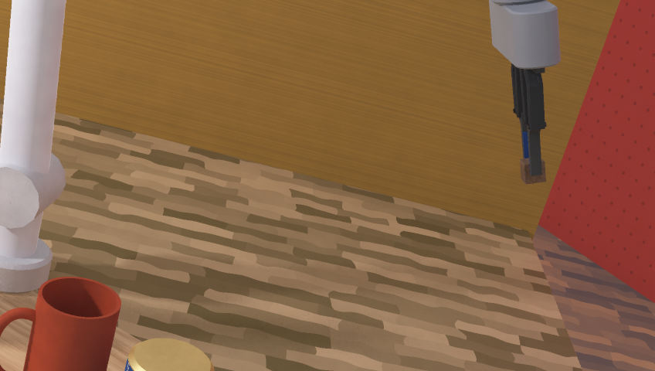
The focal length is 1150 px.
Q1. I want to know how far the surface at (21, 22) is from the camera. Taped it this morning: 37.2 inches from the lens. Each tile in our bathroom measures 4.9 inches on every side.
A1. 37.2 inches

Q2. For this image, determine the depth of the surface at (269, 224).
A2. 51.5 inches

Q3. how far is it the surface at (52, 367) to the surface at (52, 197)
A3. 8.6 inches

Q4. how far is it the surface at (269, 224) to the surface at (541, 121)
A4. 19.1 inches

